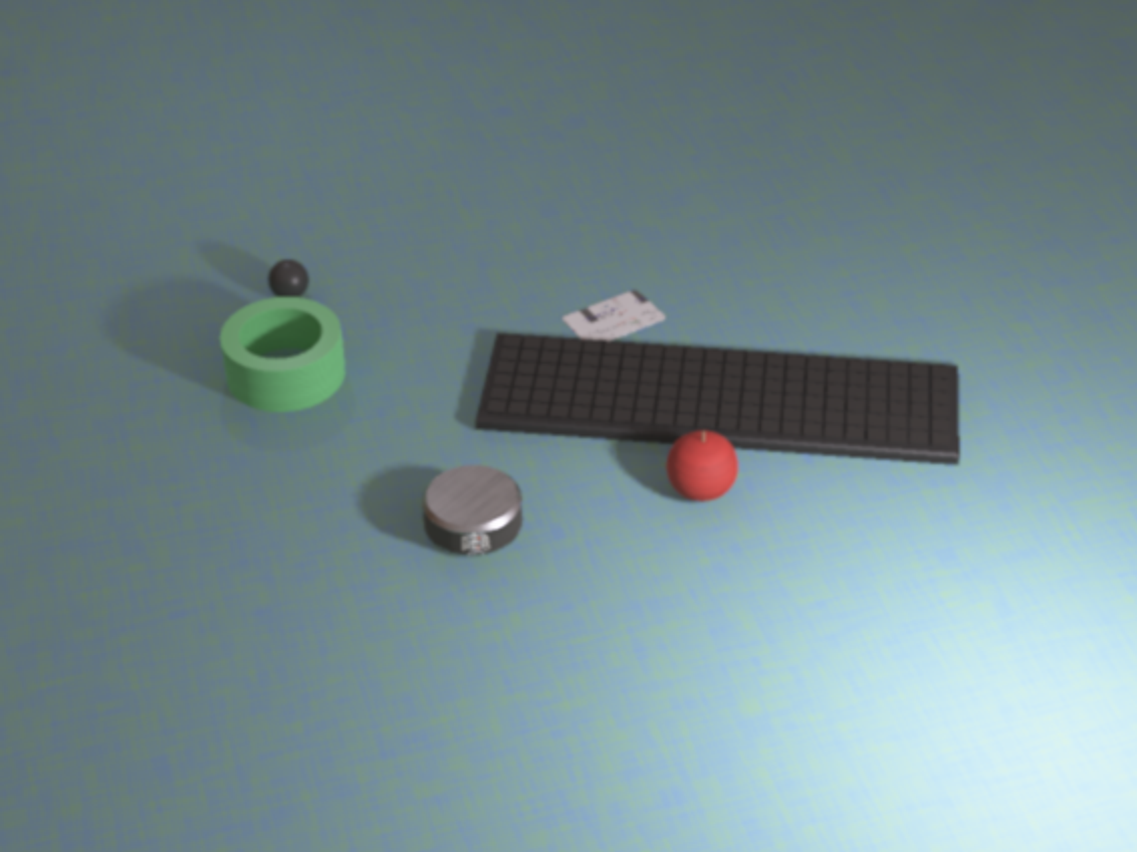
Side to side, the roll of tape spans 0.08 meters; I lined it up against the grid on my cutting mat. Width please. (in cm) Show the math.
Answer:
Physical size ≈ 8.0 cm (from the question)
There's nothing to calculate: the width is 8.0 cm.
